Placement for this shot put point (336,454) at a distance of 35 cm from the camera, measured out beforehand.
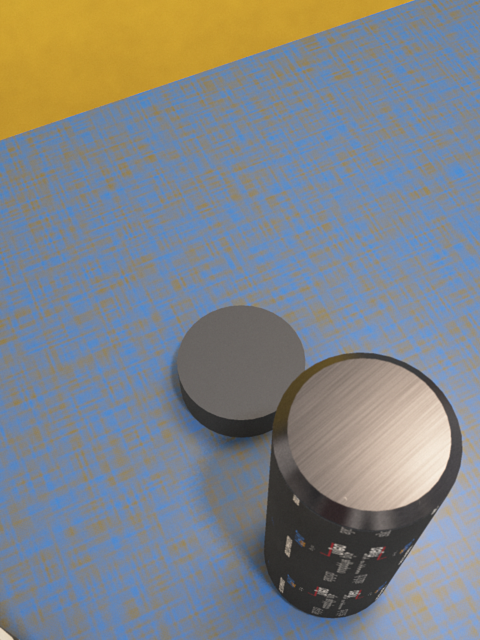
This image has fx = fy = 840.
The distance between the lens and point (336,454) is 35 cm.
